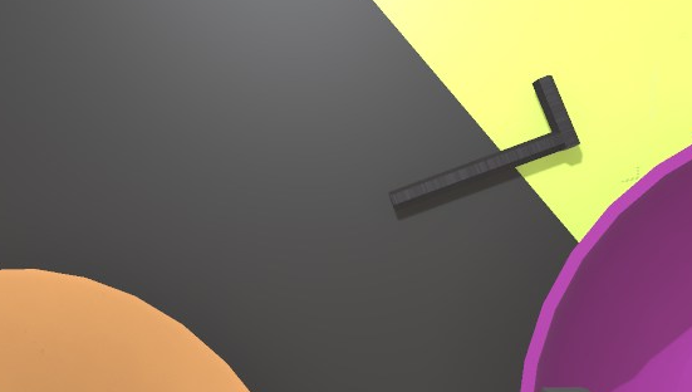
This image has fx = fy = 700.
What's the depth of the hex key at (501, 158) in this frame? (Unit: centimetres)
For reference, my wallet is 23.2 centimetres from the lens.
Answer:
22.1
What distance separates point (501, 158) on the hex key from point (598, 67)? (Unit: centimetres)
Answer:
4.2
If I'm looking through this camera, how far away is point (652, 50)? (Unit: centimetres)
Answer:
22.7
